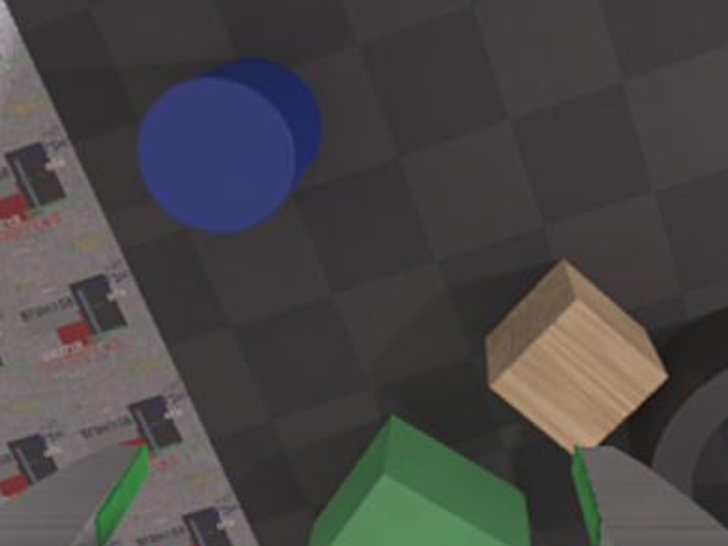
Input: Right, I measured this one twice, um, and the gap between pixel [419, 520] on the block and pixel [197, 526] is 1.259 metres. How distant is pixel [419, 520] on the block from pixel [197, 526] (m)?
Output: 1.259 metres.
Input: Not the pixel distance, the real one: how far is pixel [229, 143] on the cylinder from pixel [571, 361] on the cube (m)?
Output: Approximately 0.142 metres.
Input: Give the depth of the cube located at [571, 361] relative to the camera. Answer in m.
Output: Approximately 0.331 metres.
